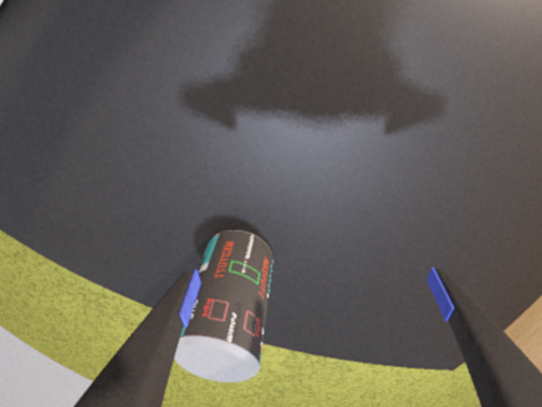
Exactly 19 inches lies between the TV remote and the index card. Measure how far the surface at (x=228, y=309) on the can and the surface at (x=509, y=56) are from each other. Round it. 11 inches
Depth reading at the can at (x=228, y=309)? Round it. 8 inches
